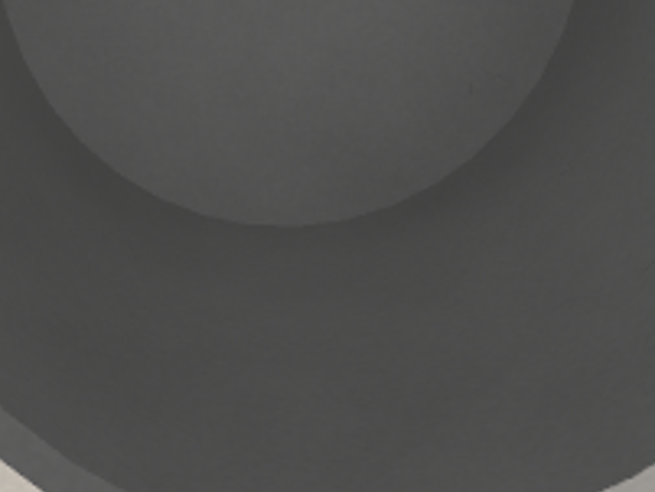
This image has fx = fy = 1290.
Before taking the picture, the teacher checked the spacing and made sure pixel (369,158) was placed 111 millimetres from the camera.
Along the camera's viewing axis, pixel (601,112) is 96 millimetres out.
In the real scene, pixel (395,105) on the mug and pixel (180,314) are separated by 32 millimetres, point to point.
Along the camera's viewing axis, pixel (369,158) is 111 millimetres out.
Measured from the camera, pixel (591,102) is 98 millimetres away.
